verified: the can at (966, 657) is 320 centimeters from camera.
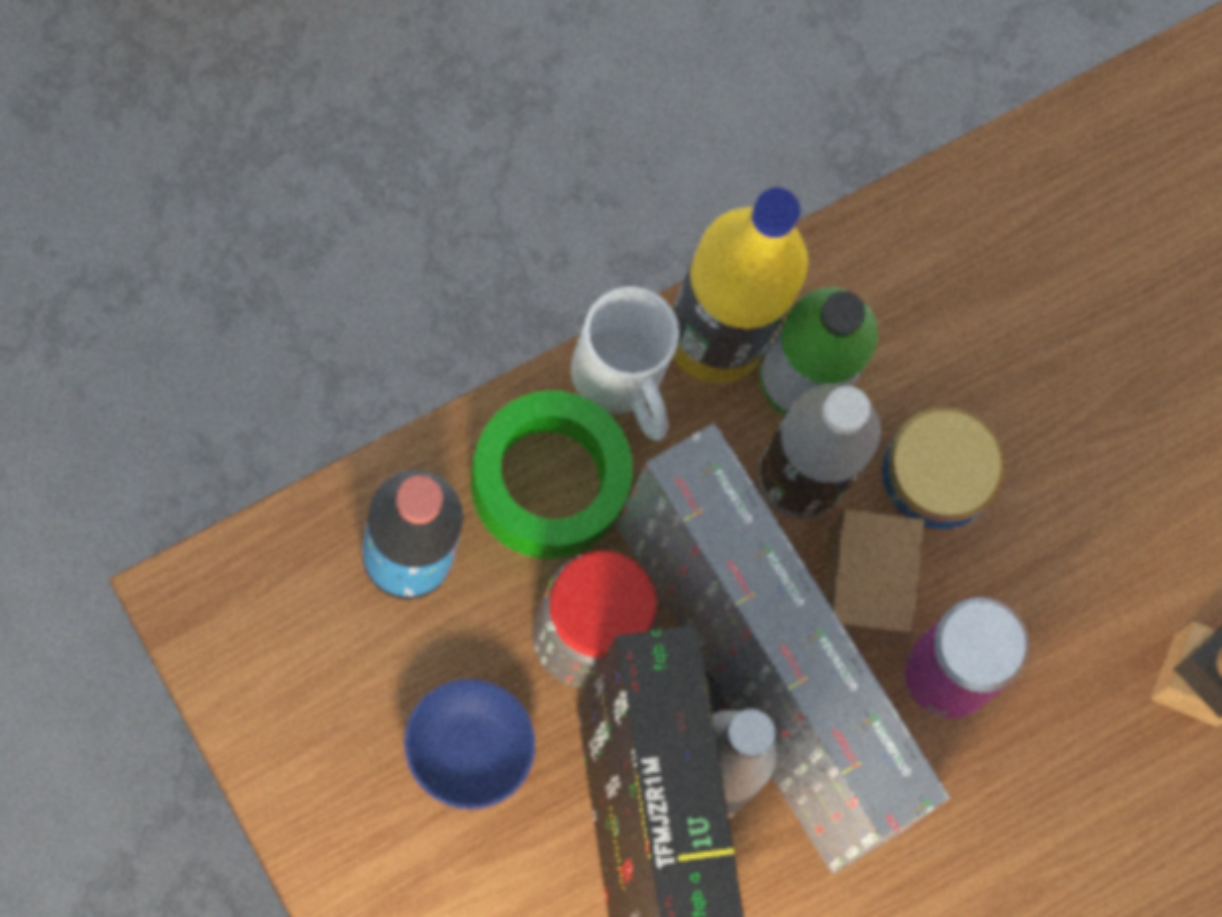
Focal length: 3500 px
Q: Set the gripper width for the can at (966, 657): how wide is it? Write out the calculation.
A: Depth ~ 320.0 cm, as given
Edge pixels: (933, 625), (999, 691)
Size in pixels = sqrt((999 - 933)**2 + (691 - 625)**2) = 93 px
Physical size = depth * size in pixels / focal length = 320.0 * 93 / 3500 = 8.5 cm
